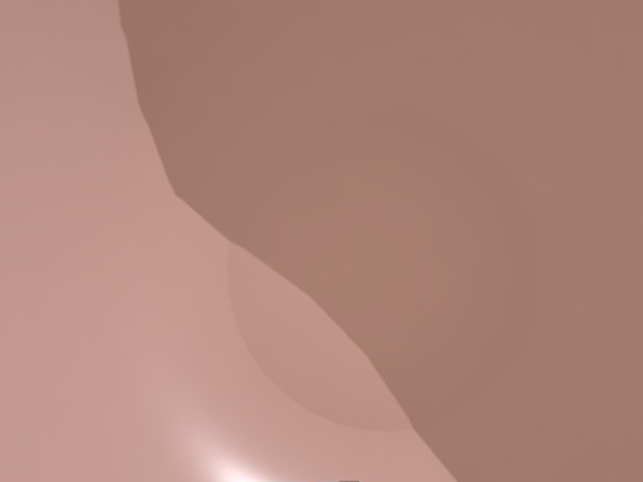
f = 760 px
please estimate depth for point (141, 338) Approx. 4.8 in
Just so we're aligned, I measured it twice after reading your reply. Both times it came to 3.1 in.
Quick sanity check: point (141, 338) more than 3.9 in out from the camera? No
